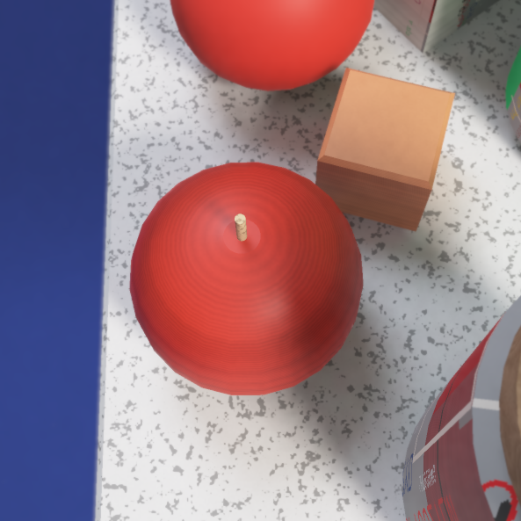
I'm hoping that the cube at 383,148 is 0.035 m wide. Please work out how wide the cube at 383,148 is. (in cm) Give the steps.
Distance from the camera ~ 23.4 cm
Edges: (325, 134), (438, 163)
Size in pixels = sqrt((438 - 325)**2 + (163 - 134)**2) = 117 px
Focal length ~ 830 px
Actual size = distance from the camera * size in pixels / focal length = 23.4 * 117 / 830 = 3.3 cm
